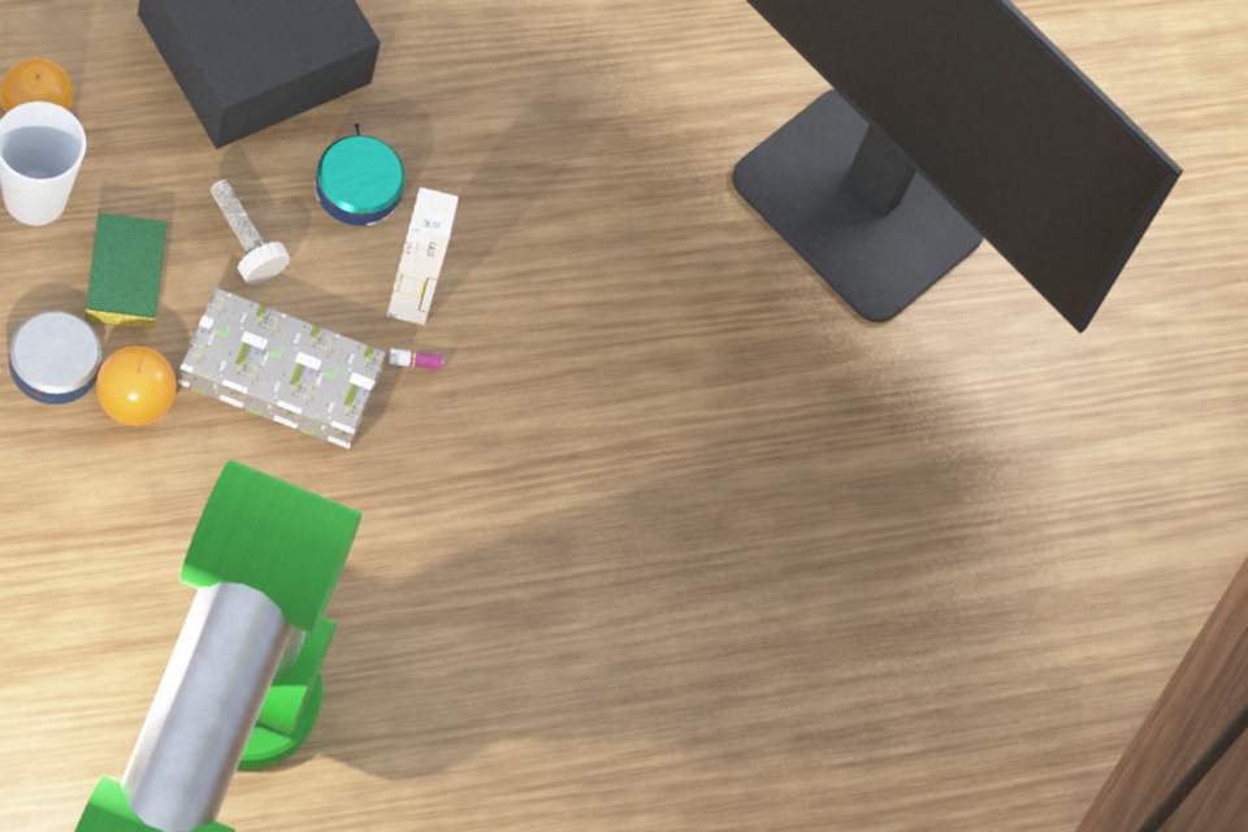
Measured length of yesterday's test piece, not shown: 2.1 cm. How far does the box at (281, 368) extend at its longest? About 17 cm.
